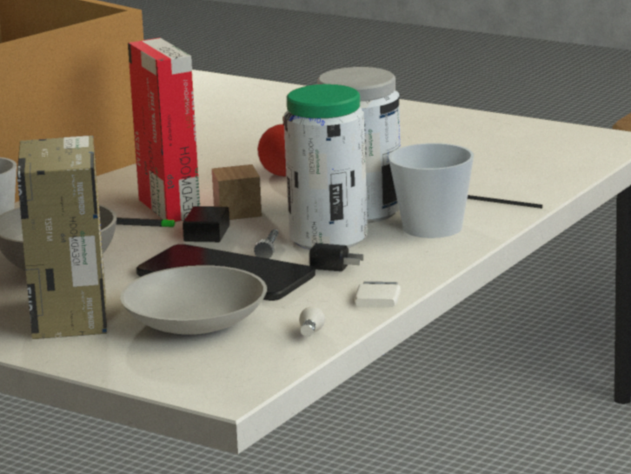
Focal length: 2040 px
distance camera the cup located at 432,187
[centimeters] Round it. 197cm.
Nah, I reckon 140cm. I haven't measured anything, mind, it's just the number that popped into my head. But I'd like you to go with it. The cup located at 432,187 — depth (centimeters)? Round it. 197cm.
